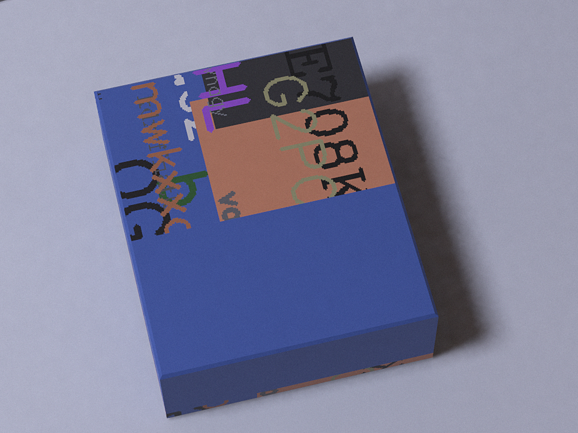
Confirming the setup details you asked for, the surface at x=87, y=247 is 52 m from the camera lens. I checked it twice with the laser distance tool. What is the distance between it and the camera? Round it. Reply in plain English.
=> It looks closer to 52 cm, so I'd double-check that 52 m.
